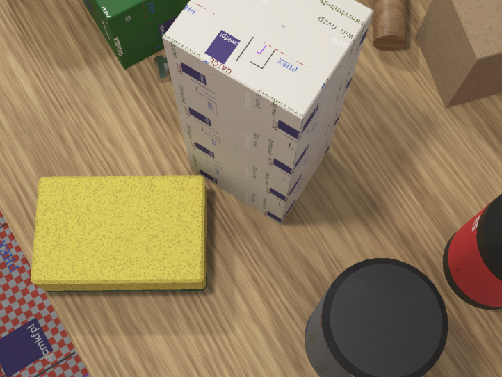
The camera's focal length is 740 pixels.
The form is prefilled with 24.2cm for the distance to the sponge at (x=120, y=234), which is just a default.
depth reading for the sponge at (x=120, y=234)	48.2cm.
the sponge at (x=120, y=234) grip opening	7.6cm.
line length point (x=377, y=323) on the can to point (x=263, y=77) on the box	14.2cm.
